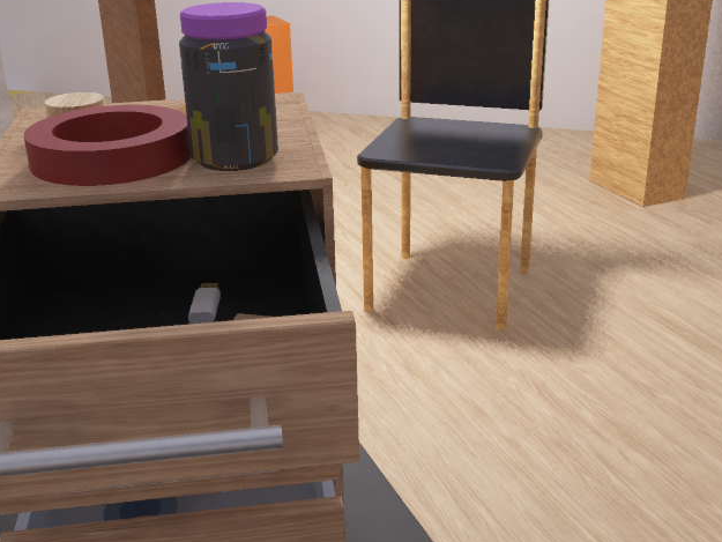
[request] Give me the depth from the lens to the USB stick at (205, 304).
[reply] around 61.9 cm
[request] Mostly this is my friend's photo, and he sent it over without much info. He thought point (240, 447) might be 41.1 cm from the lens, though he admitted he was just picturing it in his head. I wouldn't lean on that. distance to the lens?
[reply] around 42.1 cm
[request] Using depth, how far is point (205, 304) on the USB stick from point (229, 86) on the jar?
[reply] around 14.7 cm
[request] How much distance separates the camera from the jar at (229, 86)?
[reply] around 58.9 cm
